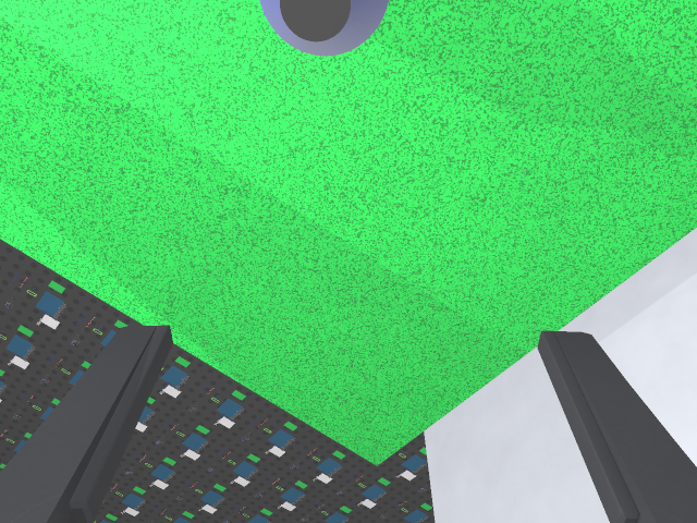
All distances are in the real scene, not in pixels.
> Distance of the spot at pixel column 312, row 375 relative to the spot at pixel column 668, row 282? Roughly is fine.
43 centimeters
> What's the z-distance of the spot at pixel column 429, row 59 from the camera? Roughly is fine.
47 centimeters
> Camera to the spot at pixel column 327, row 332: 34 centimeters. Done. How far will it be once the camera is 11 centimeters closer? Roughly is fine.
23 centimeters
